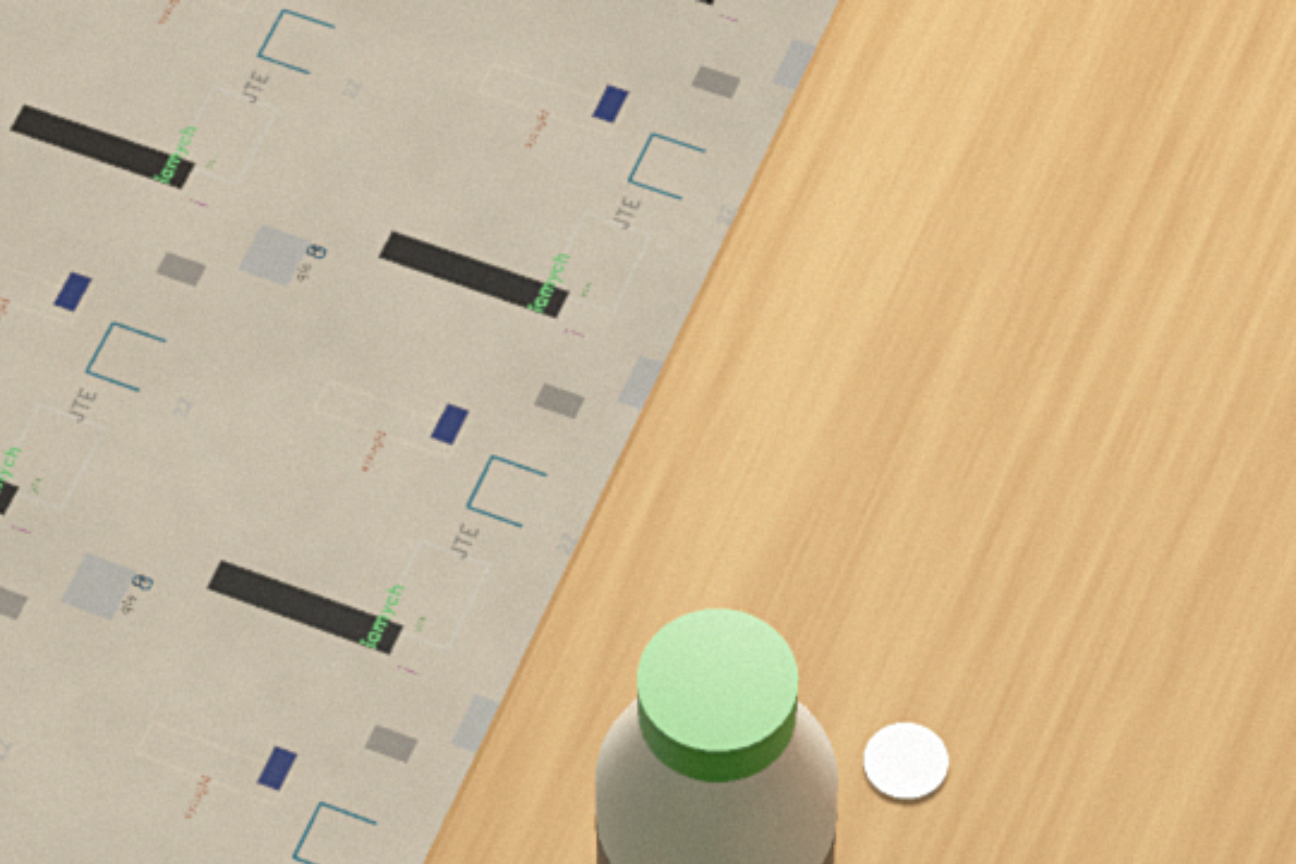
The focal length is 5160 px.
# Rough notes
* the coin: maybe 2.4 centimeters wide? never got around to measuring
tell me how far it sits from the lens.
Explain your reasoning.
True span ≈ 1.8 cm
Edges: (863, 762), (947, 762)
Span in the image = 947 − 863 = 84 px
Depth = focal length × true span / span in the image = 5160 × 1.8 / 84 = 110.6 cm
